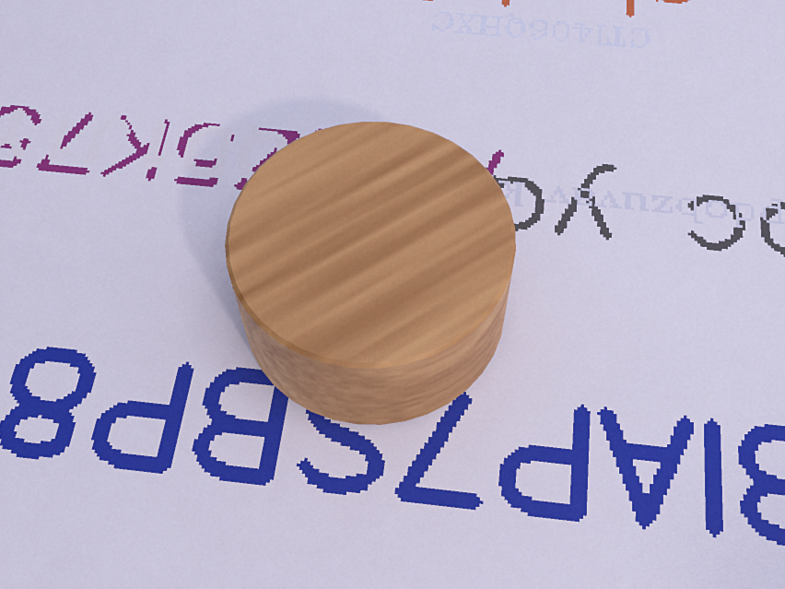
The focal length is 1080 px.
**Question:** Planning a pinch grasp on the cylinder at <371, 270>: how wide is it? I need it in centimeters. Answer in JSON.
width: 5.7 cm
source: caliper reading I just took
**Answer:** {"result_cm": 5.7}

